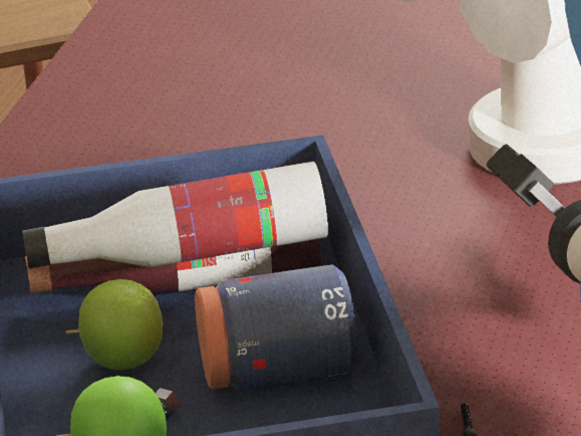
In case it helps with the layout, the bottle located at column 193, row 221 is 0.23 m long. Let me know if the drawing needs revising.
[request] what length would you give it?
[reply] 0.23 m
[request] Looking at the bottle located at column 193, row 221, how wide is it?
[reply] ~0.06 m
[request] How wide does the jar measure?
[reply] ~0.08 m
